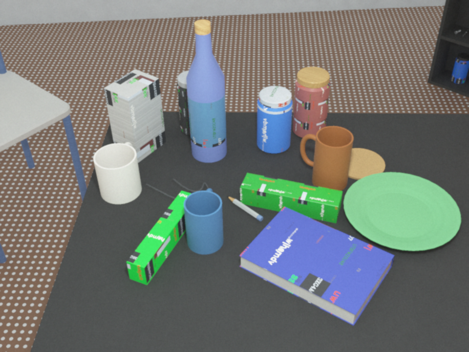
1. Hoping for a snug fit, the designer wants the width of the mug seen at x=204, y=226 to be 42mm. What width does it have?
63mm.
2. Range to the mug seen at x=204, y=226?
1010mm.
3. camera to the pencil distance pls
1131mm.
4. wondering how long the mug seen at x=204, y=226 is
113mm.
